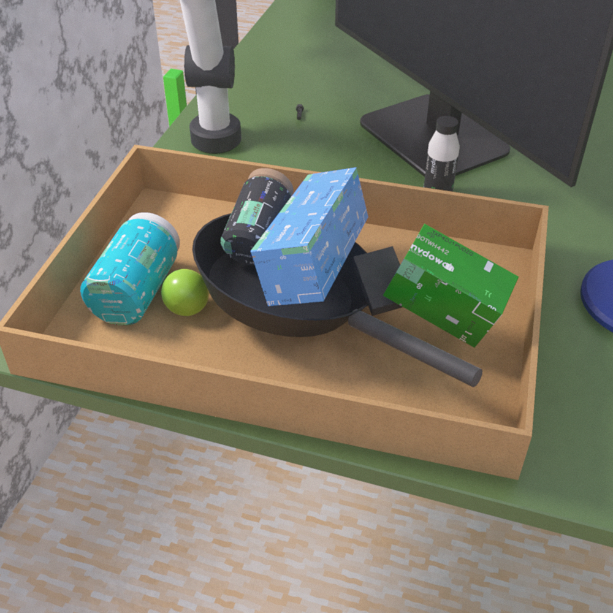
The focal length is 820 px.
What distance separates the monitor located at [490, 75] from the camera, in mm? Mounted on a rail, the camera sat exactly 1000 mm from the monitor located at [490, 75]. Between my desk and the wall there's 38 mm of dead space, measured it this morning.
1000
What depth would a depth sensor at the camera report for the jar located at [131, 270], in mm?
841
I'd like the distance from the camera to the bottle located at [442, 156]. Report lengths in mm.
987
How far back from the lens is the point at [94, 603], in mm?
1402
